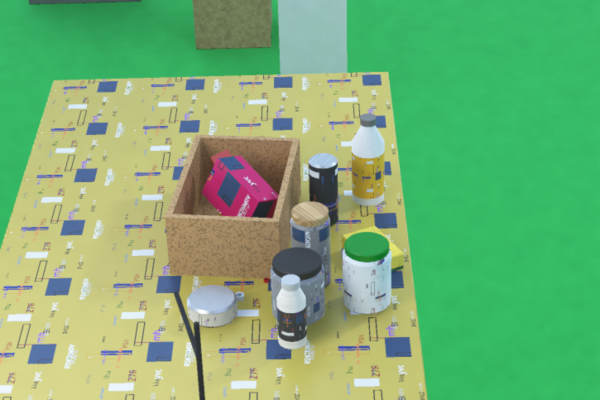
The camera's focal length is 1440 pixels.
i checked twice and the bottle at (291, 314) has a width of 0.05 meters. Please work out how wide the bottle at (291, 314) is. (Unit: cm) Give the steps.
Physical size ≈ 5.0 cm (from the question)
There's nothing to calculate: the width is 5.0 cm.
